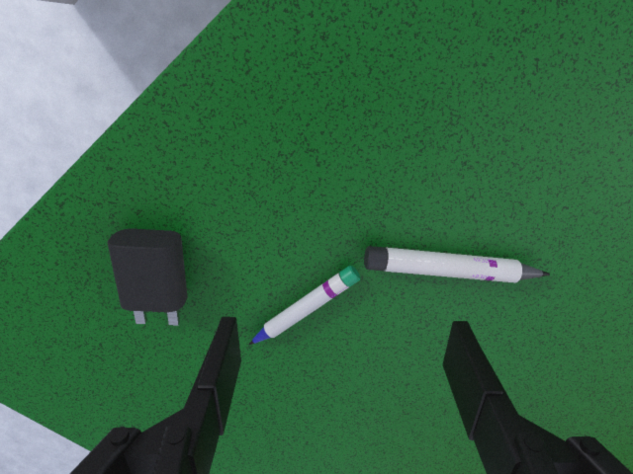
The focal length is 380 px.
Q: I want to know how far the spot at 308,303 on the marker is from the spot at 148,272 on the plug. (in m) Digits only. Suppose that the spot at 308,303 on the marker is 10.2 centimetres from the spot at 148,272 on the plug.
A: 0.102
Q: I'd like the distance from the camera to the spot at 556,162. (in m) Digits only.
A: 0.226
